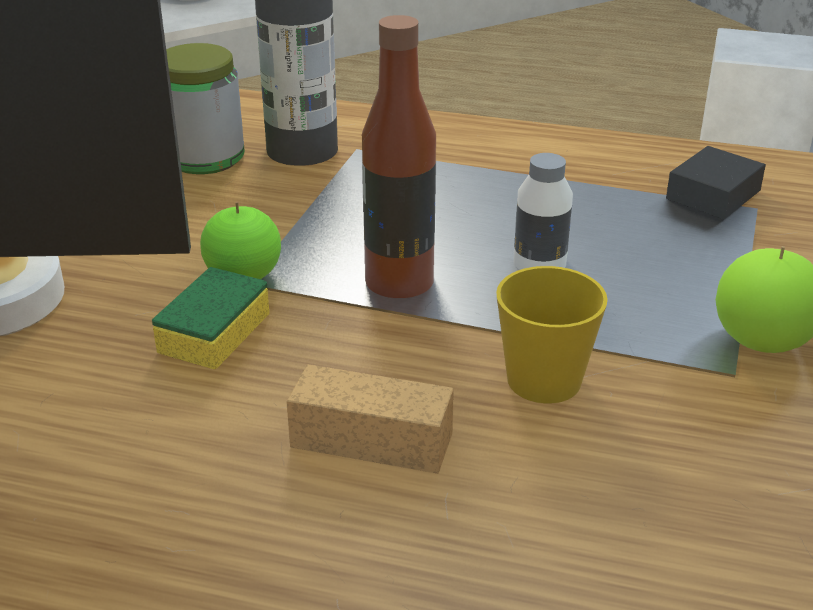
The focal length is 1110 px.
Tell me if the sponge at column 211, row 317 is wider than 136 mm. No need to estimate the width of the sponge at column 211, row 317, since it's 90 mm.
nope
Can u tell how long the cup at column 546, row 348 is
The span of the cup at column 546, row 348 along its longest direction is 143 mm.
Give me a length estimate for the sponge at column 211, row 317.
The true length of the sponge at column 211, row 317, not its pixel size, is 130 mm.
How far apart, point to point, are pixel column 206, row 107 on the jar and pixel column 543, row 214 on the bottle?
The vector from pixel column 206, row 107 on the jar to pixel column 543, row 214 on the bottle has a length of 513 mm.
